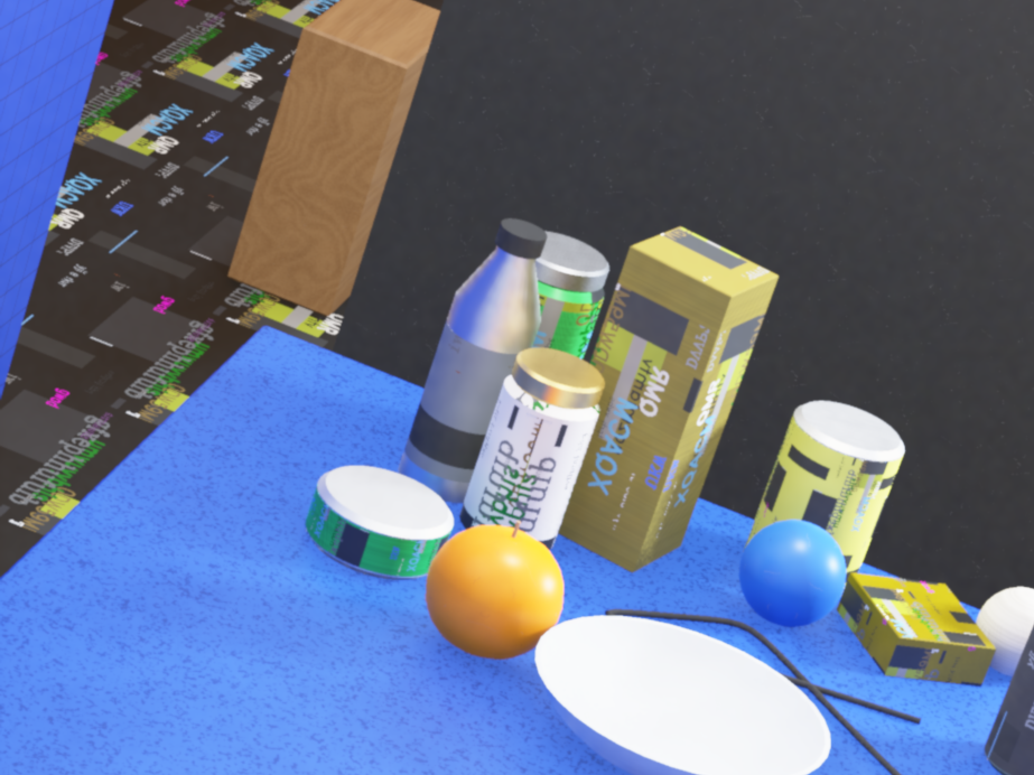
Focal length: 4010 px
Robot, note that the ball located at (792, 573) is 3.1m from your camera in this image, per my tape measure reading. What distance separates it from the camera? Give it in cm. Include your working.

Distance from the camera = 310.0 cm, as given
So the depth is 310.0 cm.
